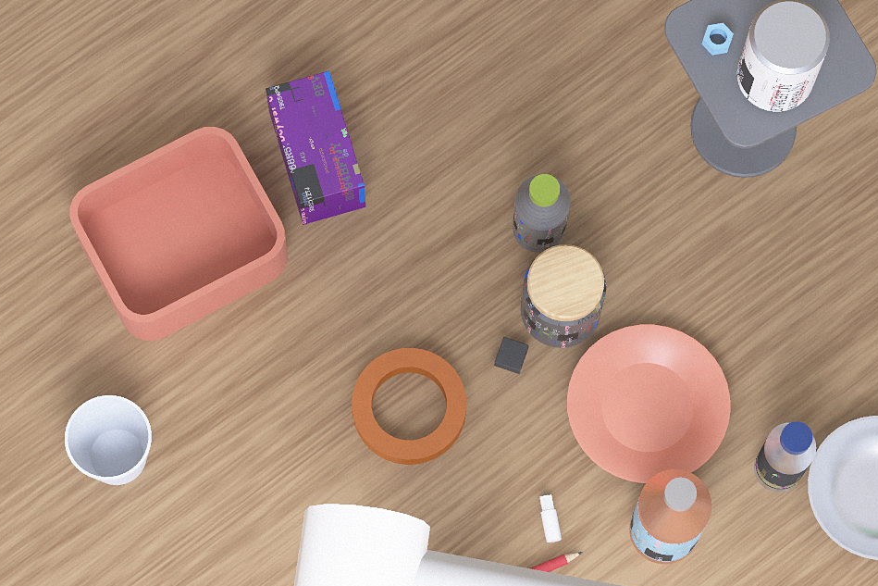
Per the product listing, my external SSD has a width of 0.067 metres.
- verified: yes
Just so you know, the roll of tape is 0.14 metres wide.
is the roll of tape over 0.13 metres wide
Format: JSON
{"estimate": true}

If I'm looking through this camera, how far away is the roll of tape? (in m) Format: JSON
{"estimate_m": 3.39}

